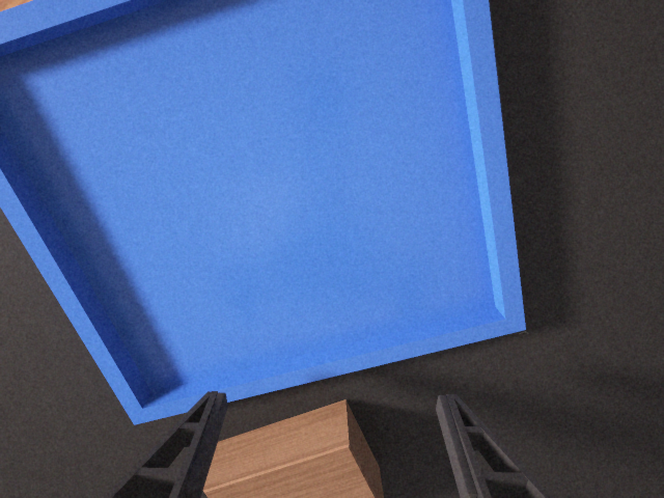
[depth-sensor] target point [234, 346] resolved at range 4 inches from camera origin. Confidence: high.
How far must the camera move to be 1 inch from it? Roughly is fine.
3 inches

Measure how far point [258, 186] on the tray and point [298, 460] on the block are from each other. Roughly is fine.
3 inches

